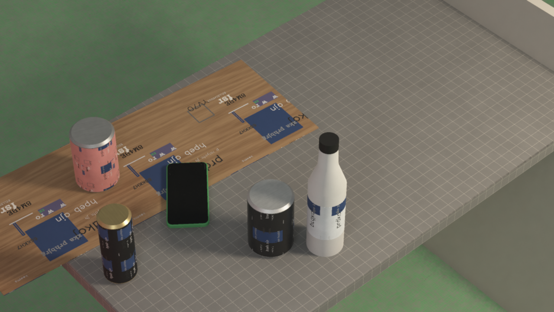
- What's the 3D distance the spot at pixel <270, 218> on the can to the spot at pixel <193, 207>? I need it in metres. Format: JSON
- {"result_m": 0.18}
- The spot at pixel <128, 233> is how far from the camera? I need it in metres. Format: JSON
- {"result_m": 2}
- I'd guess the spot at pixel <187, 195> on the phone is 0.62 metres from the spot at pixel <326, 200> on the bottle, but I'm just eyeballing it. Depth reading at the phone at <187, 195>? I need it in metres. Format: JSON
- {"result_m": 2.2}
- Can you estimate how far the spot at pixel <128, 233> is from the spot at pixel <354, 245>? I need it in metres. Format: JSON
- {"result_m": 0.37}
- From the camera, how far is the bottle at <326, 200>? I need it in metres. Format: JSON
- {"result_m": 2.02}
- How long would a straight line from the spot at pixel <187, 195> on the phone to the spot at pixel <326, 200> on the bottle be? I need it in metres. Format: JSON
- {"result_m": 0.28}
